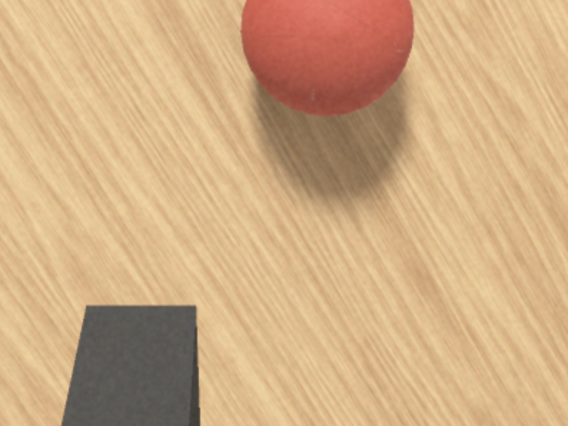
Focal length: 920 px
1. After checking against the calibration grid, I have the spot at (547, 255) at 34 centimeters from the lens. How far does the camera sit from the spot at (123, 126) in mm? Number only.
318
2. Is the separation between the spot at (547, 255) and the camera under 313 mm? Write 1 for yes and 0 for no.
0
